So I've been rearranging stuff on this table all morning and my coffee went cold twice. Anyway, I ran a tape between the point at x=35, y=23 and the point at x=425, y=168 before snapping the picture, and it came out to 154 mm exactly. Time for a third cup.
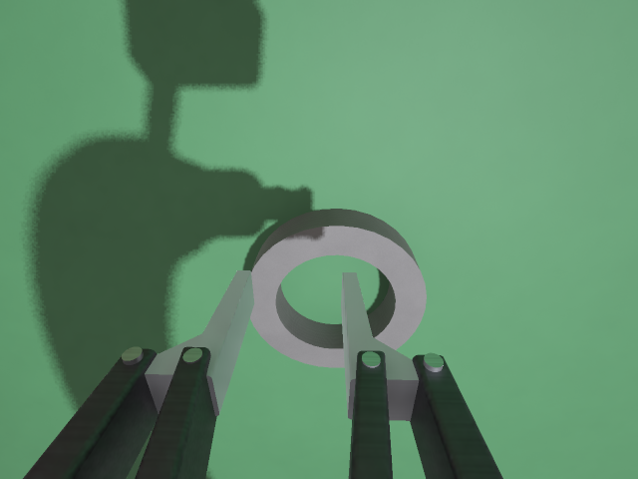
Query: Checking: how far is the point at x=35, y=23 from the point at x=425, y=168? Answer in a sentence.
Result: It's 154 mm, as stated.
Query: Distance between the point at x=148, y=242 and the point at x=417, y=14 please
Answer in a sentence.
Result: It comes to 148 mm.
